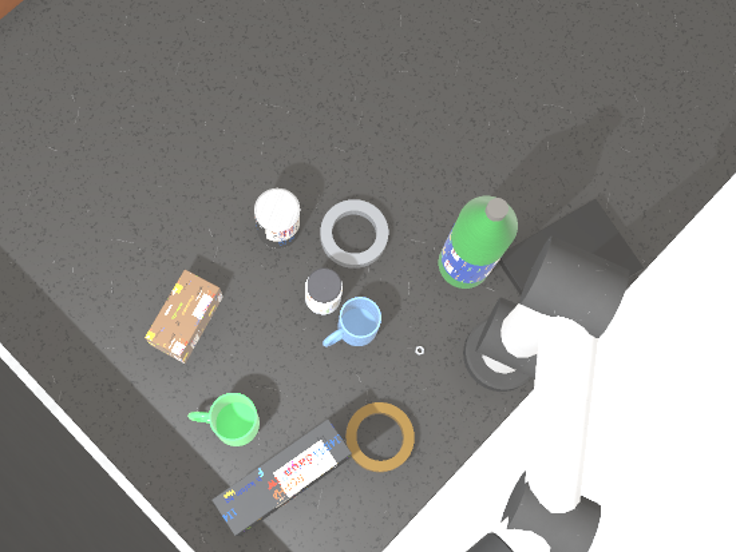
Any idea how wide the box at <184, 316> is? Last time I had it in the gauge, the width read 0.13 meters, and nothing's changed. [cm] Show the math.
Actual size = 13.0 cm (as stated)
There's nothing to calculate: the width is 13.0 cm.
